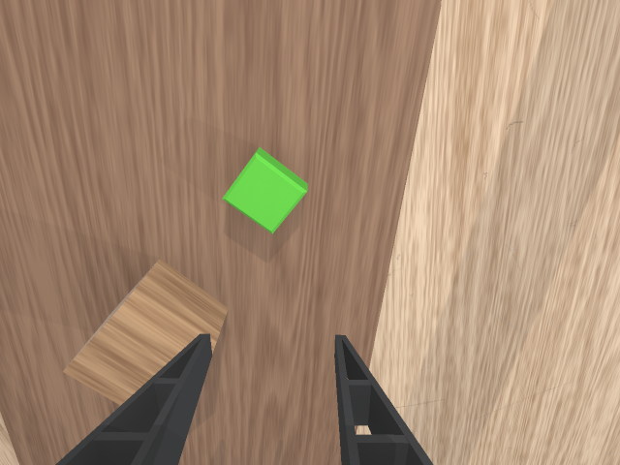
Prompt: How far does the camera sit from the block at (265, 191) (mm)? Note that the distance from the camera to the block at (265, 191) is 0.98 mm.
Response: I think there's been a mix-up: it looks like 155 mm, not 0.98 mm.

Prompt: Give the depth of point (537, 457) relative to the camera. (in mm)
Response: roughly 248 mm

